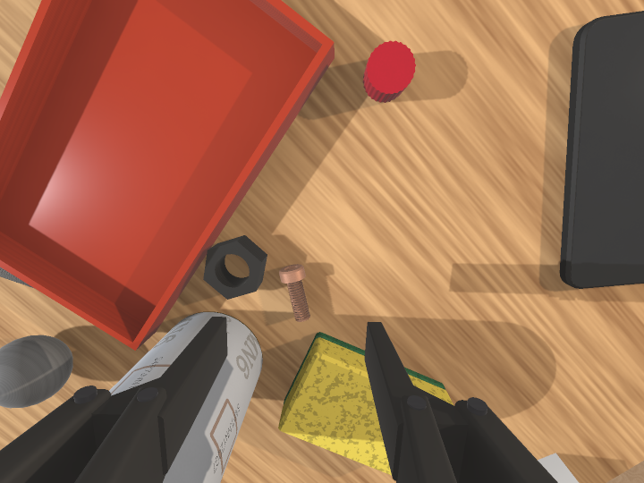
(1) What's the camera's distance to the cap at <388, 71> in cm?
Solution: approximately 15.3 cm
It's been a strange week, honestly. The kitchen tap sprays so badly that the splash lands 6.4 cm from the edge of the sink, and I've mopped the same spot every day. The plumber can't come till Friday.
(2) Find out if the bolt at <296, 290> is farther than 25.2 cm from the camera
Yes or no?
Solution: no
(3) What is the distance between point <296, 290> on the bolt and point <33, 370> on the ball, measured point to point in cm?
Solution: approximately 16.2 cm
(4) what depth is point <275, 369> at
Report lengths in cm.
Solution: approximately 21.8 cm
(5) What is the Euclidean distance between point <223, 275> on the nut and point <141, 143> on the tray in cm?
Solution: approximately 9 cm
